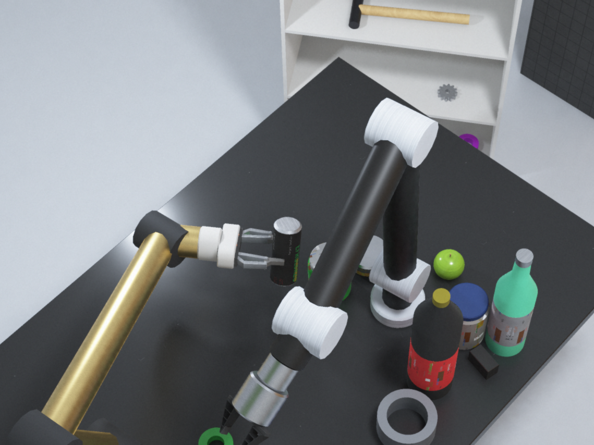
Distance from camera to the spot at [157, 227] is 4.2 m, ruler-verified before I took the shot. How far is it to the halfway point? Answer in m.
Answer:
2.1
